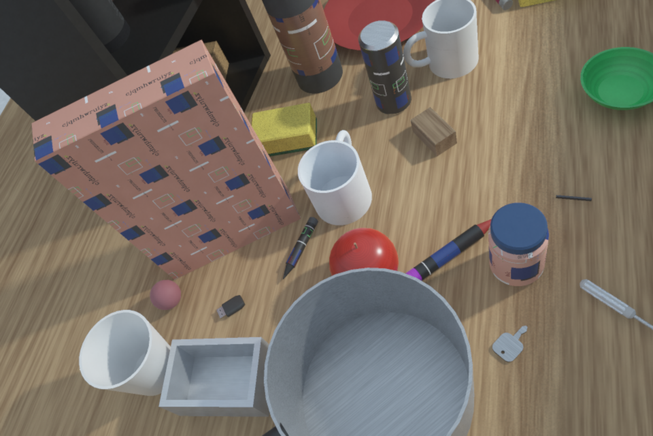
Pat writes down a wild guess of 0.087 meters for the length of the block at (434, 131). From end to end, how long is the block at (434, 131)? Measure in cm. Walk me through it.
Depth ≈ 76.6 cm
Opposite edges: (418, 115), (450, 147)
Apparent size = √((450 − 418)² + (147 − 115)²) = 45 px
Focal length ≈ 560 px
Physical size = depth × apparent size ÷ focal length = 76.6 × 45 ÷ 560 = 6.2 cm
